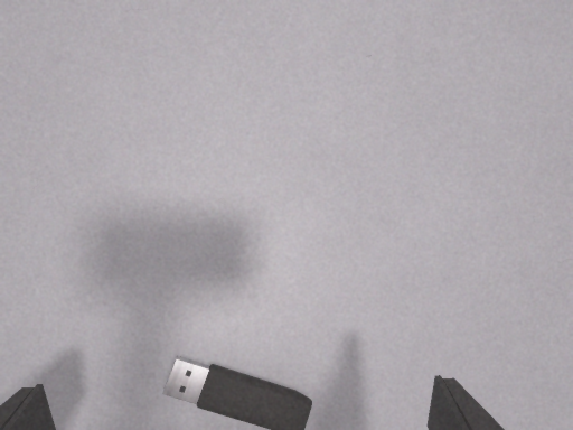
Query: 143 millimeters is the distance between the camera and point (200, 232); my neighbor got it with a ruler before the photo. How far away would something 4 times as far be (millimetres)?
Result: 572
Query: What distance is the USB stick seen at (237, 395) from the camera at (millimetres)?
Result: 133
